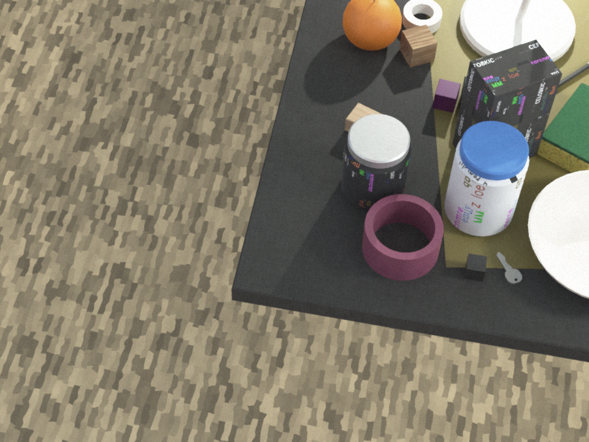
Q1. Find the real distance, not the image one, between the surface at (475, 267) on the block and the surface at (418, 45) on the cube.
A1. 0.35m

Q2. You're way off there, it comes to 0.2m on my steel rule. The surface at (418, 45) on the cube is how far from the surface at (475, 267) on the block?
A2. 0.2m

